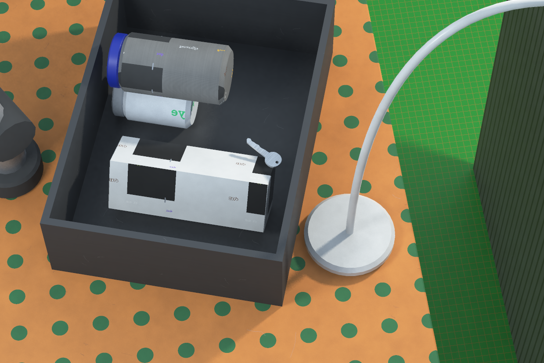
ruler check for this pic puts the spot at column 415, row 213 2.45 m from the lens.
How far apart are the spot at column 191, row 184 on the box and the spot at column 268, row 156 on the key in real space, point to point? The vector from the spot at column 191, row 184 on the box to the spot at column 268, row 156 on the key has a length of 0.08 m.
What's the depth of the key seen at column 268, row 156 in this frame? The key seen at column 268, row 156 is at a depth of 1.58 m.
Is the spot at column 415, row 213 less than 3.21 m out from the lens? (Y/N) Y
